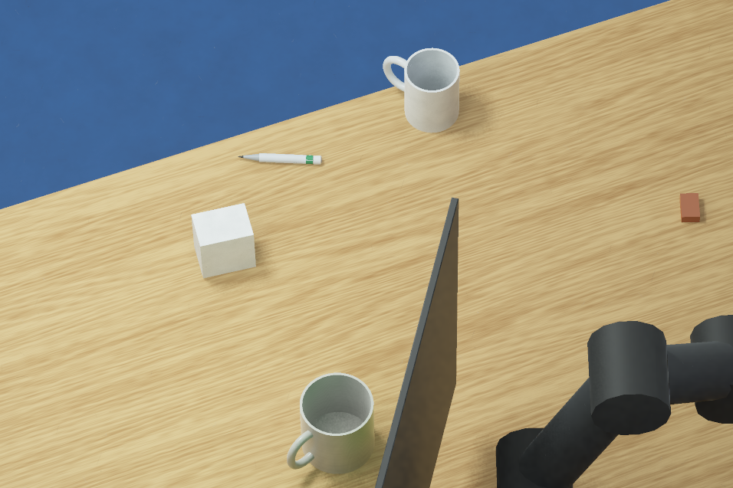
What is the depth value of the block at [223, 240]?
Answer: 440 cm
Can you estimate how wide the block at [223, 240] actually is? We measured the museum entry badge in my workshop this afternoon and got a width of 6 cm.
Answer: 7 cm
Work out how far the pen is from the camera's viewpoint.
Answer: 454 cm
